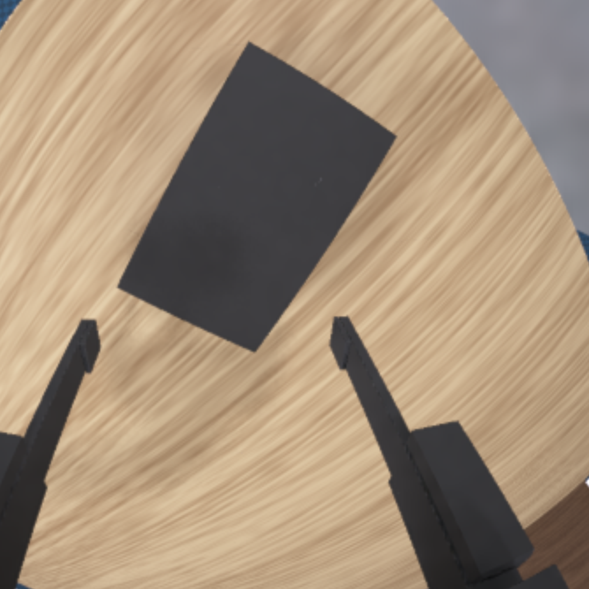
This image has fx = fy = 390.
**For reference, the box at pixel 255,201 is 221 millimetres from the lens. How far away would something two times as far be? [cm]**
That comes to 44.2 centimeters.

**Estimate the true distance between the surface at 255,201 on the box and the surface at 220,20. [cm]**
Between the surface at 255,201 on the box and the surface at 220,20, the distance is 13.6 centimeters.

